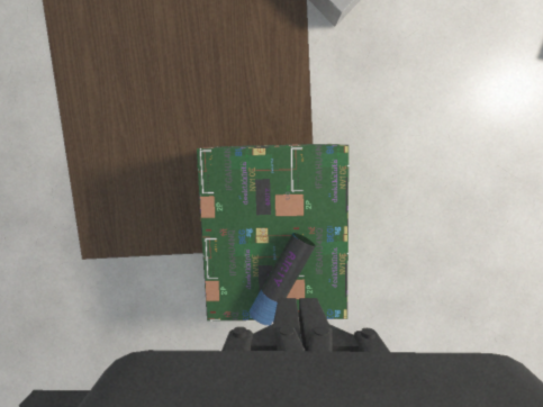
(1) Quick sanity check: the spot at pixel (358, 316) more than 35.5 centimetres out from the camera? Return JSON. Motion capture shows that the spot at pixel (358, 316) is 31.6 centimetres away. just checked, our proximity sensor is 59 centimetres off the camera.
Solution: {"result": false}
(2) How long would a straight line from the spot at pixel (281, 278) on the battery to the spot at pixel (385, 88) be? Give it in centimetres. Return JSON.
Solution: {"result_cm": 17.6}
